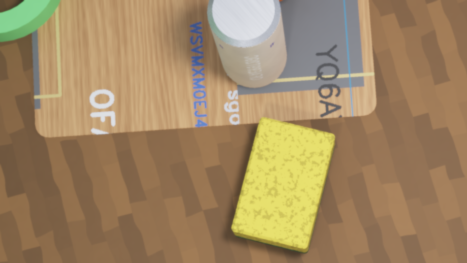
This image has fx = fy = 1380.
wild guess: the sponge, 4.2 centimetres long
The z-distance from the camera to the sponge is 107.7 centimetres.
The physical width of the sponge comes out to 6.2 centimetres.
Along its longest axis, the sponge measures 9.6 centimetres.
